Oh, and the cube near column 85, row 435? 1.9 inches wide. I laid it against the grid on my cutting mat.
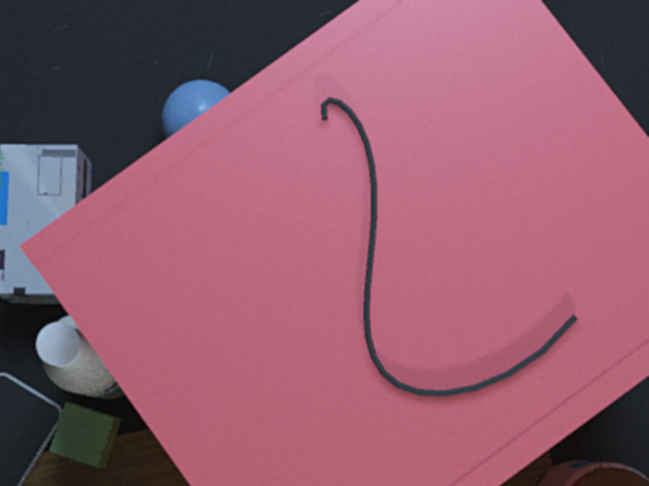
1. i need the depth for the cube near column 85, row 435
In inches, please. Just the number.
44.5
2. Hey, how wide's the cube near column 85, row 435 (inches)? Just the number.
1.9
